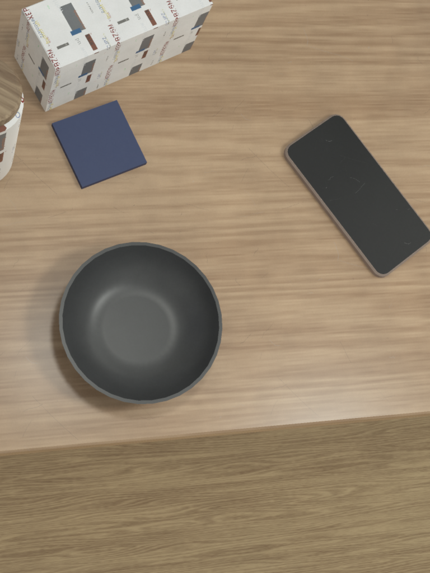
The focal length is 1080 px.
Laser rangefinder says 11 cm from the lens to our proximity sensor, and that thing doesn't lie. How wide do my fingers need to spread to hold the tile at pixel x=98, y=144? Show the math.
Depth ≈ 99.9 cm
Endpoints: (67, 158), (130, 128)
Apparent size = √((130 − 67)² + (158 − 128)²) = 70 px
Physical size = depth × apparent size / focal length = 99.9 × 70 / 1080 = 6.5 cm
